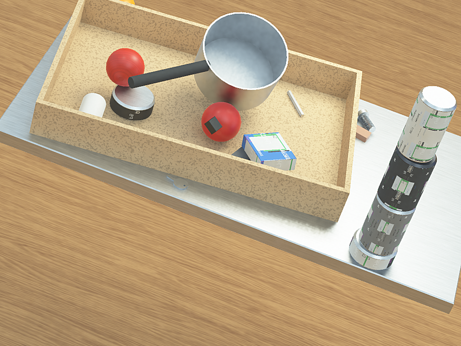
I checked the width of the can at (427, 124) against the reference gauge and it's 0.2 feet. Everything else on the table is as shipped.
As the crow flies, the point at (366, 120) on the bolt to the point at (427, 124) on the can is 1.6 feet.
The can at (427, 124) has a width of 0.2 feet.
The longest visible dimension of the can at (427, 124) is 0.4 feet.
